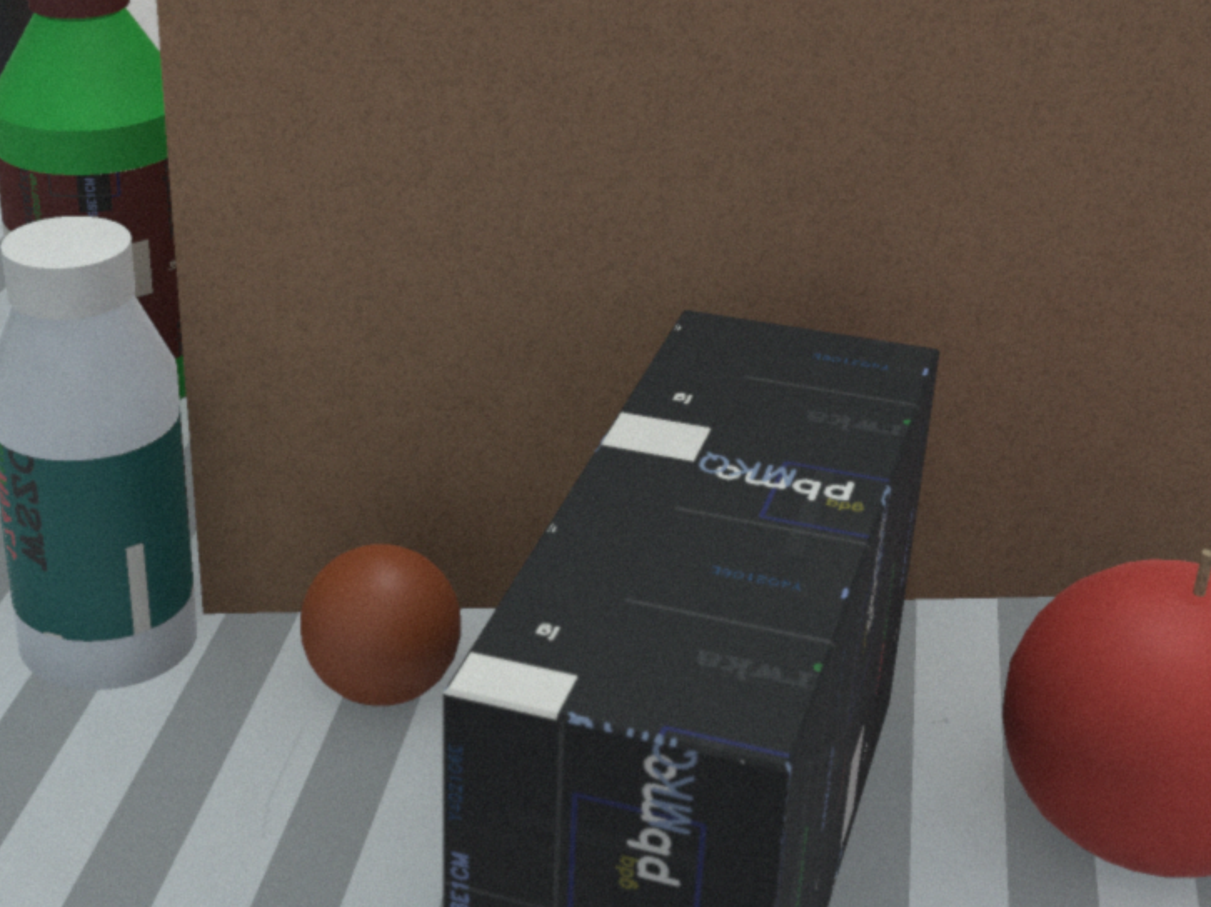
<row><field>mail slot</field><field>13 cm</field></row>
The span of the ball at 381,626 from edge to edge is 3.9 cm.
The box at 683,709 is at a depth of 32.2 cm.
